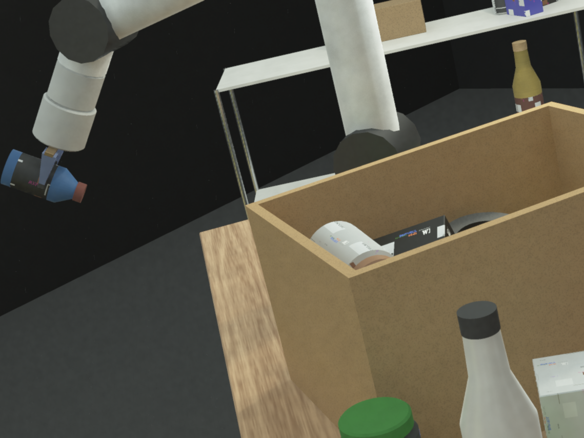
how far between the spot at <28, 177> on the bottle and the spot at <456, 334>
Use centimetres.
88.6 cm

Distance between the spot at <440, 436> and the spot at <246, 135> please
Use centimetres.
375.3 cm

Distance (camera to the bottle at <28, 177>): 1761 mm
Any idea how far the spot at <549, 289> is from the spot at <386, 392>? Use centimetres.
18.9 cm

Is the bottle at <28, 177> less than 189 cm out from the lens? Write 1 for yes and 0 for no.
1

